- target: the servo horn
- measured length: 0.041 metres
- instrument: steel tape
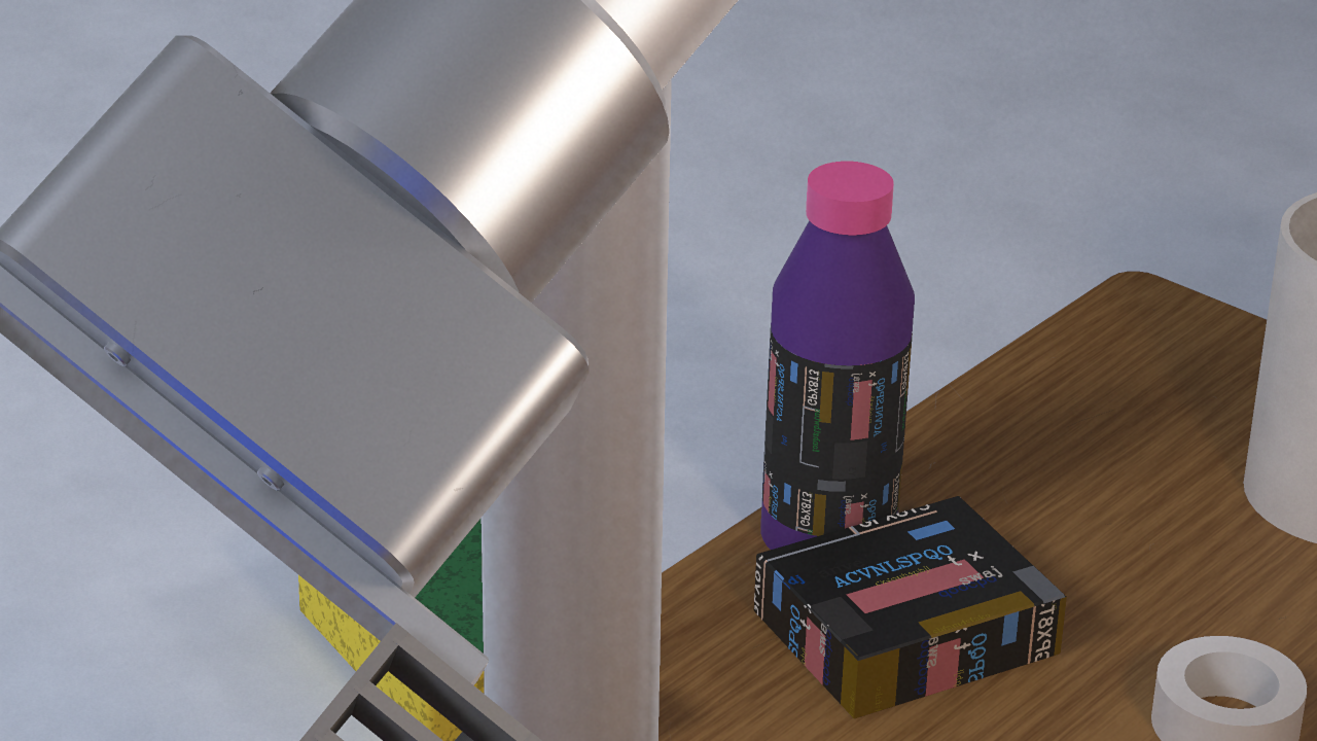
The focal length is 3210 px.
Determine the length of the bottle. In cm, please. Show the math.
Distance from the camera ~ 114.2 cm
Edge pixels: (829, 532), (851, 162)
Span in pixels = sqrt((851 - 829)**2 + (532 - 162)**2) = 371 px
Physical span = distance from the camera * span in pixels / focal length = 114.2 * 371 / 3210 = 13.2 cm
